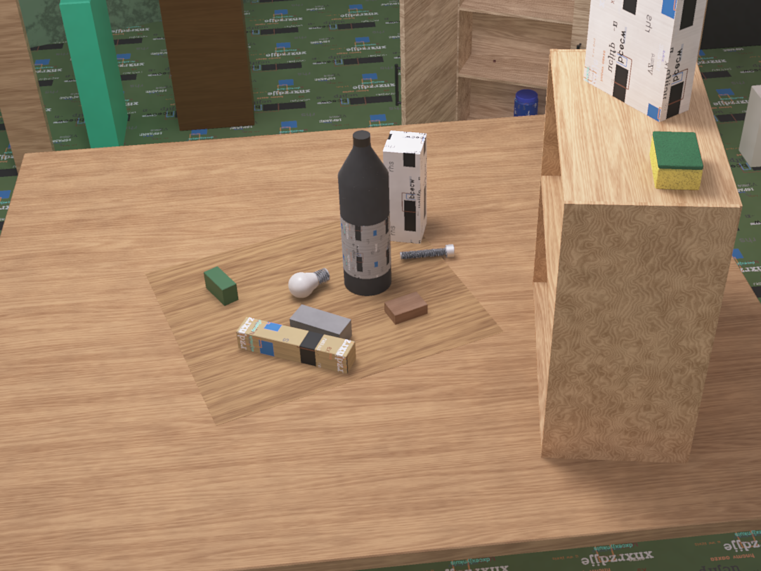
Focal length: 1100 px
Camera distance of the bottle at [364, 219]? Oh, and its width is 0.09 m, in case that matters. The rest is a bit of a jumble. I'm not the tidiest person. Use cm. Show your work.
Real span ≈ 9.0 cm (as stated)
Endpoints: (340, 214), (389, 211)
Span in pixels = √((389 − 340)² + (214 − 211)²) = 49 px
Depth = focal length × real span ÷ span in pixels = 1100 × 9.0 ÷ 49 = 202.0 cm
